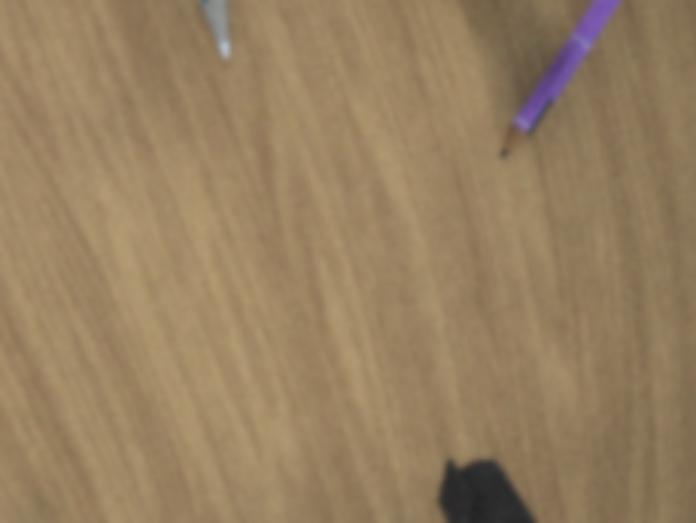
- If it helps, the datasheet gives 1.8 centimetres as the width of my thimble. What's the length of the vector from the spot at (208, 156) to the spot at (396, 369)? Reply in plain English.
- Roughly 8.9 centimetres in a straight line.
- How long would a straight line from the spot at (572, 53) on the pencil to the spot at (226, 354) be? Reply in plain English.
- I get 14.3 centimetres.
